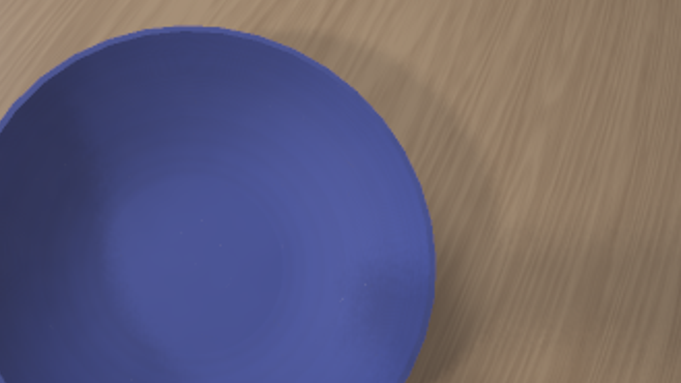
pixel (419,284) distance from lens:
27.6 centimeters
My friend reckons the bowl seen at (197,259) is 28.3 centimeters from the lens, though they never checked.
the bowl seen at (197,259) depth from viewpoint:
28.5 centimeters
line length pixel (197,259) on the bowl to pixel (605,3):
33.7 centimeters
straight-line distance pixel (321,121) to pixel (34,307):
14.9 centimeters
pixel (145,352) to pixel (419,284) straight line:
11.8 centimeters
